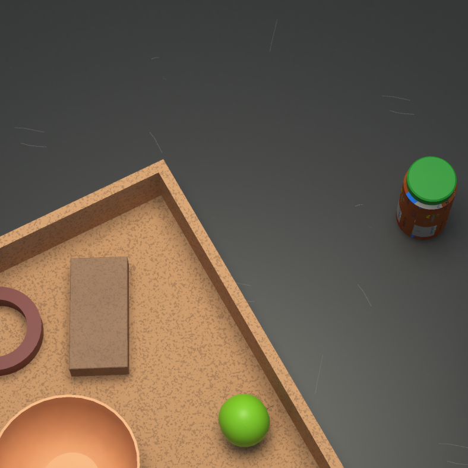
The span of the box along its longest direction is 0.5ft.
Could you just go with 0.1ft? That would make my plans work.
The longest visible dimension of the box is 0.5ft.
